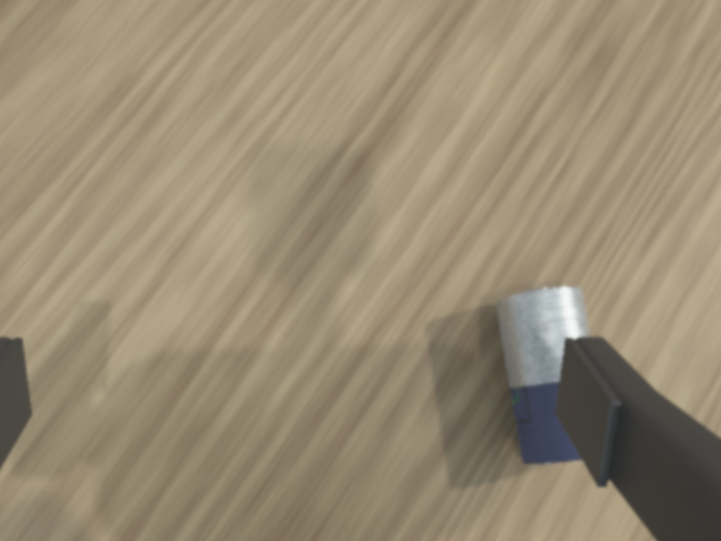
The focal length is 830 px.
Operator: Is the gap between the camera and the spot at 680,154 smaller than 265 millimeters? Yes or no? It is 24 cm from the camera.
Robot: Yes
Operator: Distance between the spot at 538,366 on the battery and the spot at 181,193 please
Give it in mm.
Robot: About 94 millimeters
